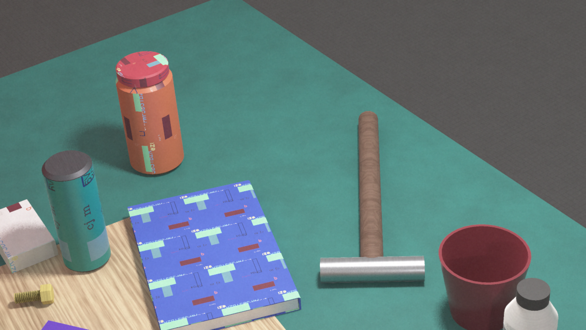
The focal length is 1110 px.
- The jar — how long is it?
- Approx. 15.1 centimetres
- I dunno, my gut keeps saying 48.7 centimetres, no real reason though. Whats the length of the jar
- Approx. 15.1 centimetres
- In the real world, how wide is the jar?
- Approx. 6.6 centimetres
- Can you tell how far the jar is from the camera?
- Approx. 130.6 centimetres
